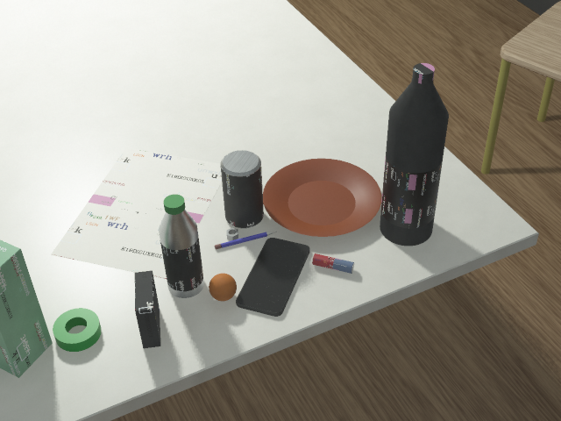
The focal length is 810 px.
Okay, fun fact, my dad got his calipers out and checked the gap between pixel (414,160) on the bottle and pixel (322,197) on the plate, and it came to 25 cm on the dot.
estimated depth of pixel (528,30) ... 246.3 cm
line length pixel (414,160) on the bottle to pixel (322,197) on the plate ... 25 cm
